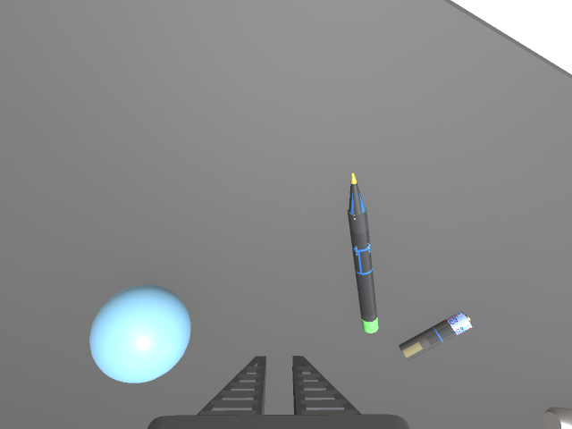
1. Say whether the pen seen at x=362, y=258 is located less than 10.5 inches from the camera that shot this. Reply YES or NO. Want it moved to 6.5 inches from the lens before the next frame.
YES
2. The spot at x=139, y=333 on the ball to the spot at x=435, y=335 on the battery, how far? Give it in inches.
6.5
